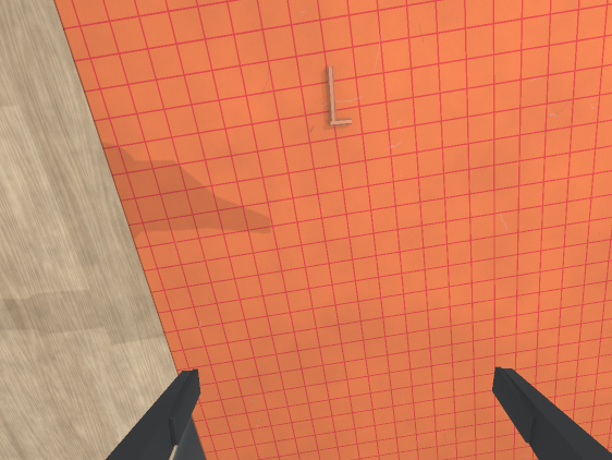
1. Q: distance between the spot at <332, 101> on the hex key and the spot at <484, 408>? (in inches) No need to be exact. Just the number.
11
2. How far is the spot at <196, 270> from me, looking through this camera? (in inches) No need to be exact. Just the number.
10
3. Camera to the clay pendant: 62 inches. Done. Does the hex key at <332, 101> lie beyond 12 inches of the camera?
no
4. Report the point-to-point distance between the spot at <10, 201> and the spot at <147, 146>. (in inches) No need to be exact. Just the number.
35
